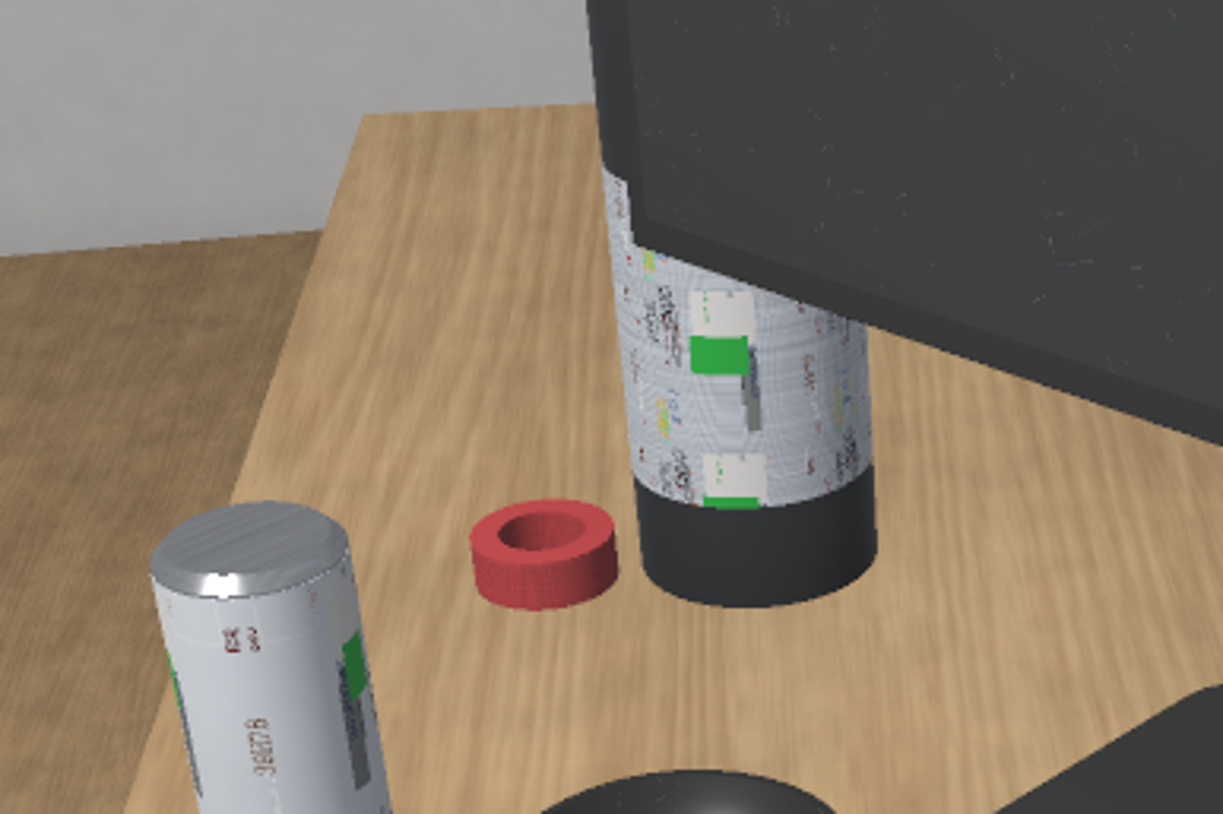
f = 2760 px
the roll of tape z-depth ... 99 cm
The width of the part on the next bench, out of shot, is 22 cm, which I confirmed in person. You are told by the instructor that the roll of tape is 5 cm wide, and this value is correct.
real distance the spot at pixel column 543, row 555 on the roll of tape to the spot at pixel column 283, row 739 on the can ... 24 cm
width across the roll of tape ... 5 cm
